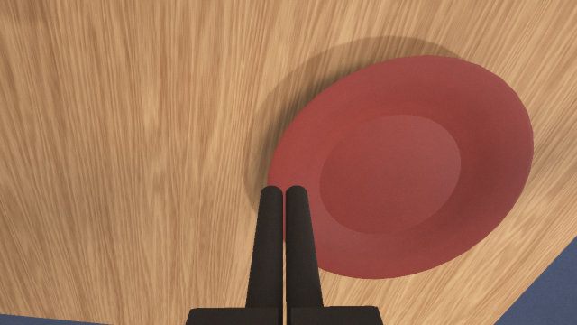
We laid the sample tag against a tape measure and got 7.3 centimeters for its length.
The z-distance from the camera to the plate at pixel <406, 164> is 27.2 centimeters.
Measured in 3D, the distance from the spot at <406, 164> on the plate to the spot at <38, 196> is 38.3 centimeters.
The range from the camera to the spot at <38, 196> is 28.7 centimeters.
